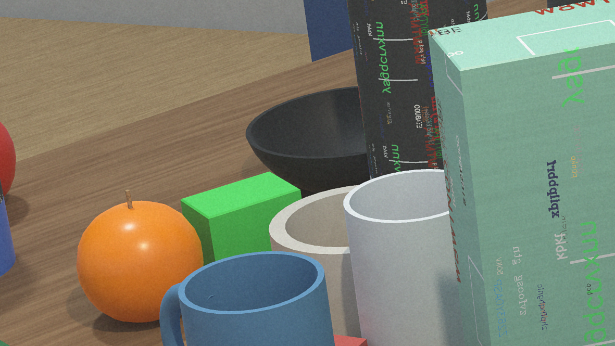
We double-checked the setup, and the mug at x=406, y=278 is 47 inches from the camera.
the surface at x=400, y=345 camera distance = 47.7 inches.
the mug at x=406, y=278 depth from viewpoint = 47 inches.
